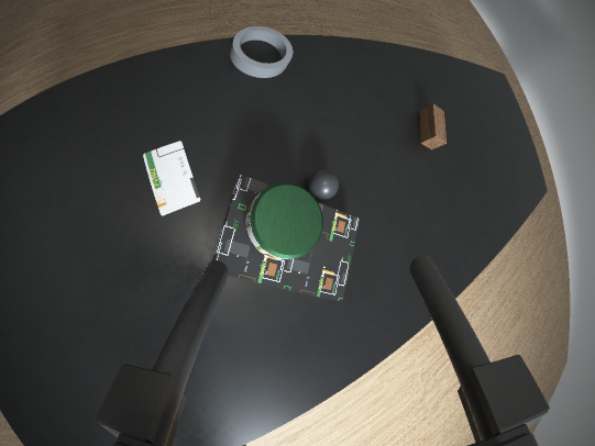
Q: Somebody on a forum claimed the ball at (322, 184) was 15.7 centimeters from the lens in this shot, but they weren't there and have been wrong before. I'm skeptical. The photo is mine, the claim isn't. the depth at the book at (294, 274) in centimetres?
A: Roughly 31.8 centimeters from the viewpoint.
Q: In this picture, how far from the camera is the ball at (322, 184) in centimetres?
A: About 33.9 centimeters.
